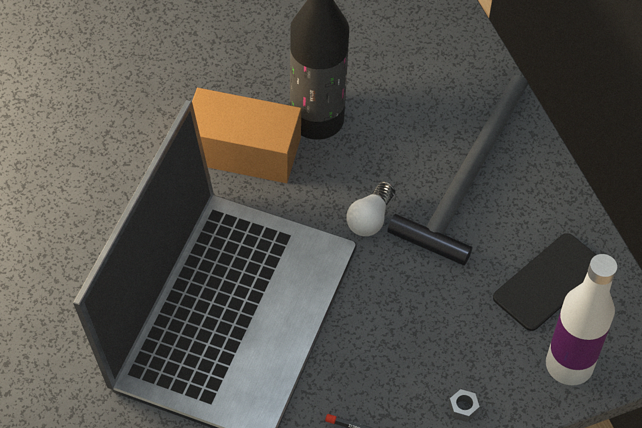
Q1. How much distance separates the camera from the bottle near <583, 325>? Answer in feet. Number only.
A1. 6

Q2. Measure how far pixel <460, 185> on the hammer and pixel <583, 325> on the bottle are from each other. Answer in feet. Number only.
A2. 1

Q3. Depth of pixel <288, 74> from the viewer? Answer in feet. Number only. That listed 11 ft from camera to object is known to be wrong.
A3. 7

